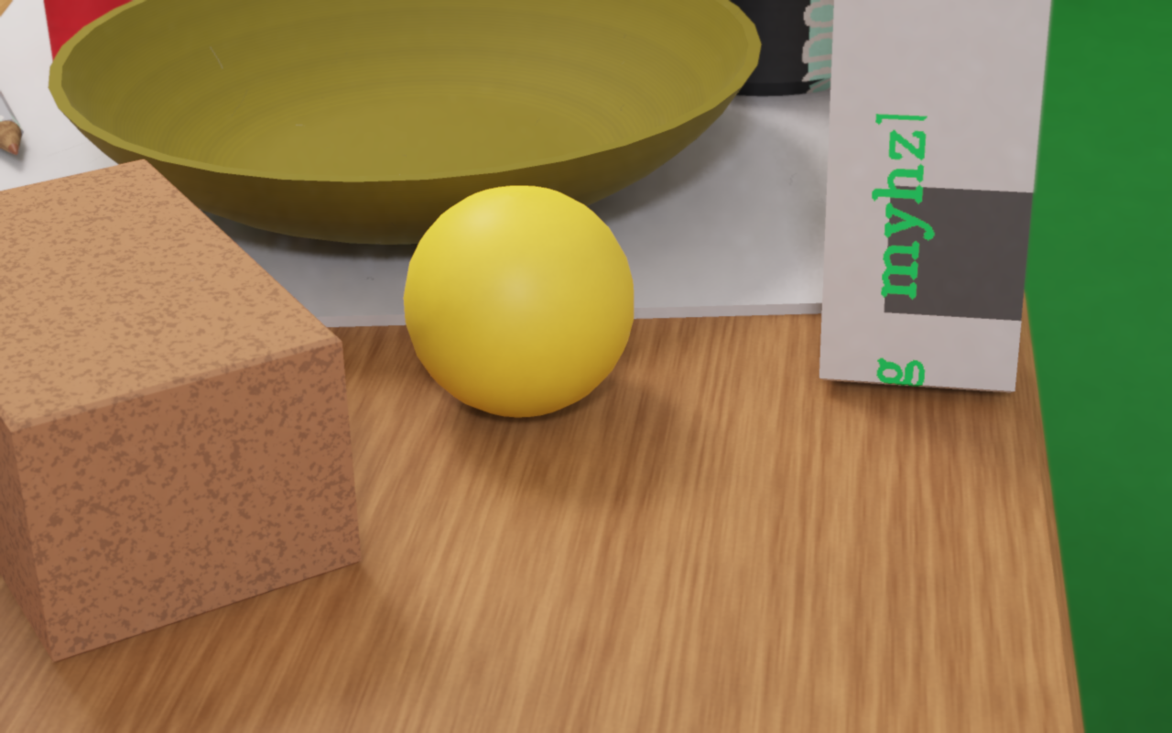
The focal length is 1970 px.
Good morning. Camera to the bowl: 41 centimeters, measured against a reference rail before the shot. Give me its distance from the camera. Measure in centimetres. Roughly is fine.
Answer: 41
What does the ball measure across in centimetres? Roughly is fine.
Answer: 3
